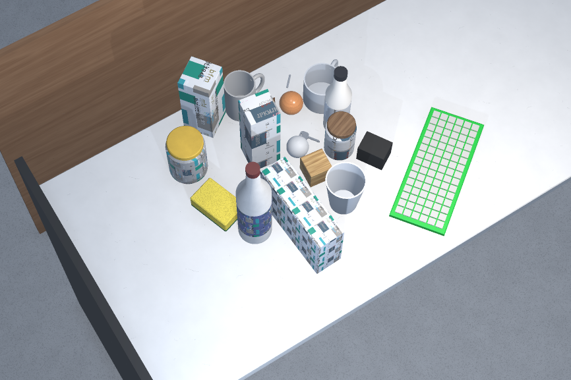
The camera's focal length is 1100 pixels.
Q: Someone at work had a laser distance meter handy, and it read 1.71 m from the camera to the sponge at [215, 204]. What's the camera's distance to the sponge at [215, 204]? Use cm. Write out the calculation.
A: Distance from the camera = 171.0 cm (from the question)
Answer: 171.0 cm
